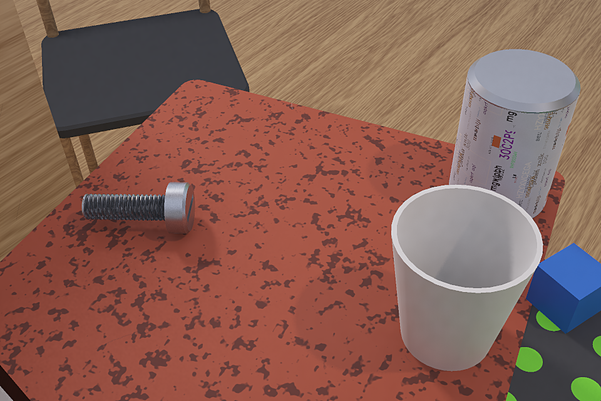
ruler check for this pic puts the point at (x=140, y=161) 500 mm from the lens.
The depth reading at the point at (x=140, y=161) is 500 mm.
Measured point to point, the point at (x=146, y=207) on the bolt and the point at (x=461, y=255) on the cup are 197 mm apart.
